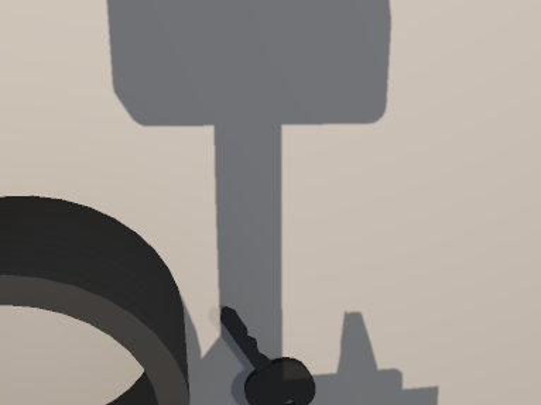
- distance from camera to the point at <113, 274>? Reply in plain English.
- That's 197 millimetres.
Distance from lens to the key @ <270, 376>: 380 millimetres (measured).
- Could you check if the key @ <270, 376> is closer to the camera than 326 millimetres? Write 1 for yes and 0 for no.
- 0
